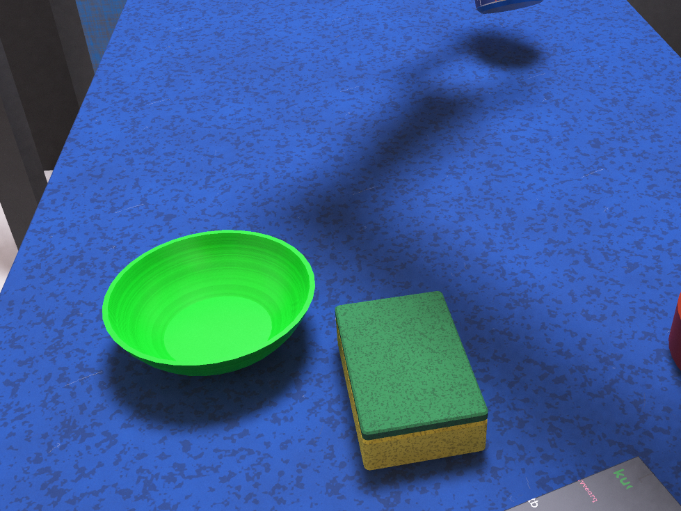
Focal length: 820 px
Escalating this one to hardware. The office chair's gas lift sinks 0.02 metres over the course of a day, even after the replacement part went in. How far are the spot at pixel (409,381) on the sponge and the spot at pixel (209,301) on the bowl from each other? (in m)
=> 0.157 metres
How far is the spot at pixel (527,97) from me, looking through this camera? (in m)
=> 0.715 metres
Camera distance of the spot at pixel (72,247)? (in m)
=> 0.572 metres
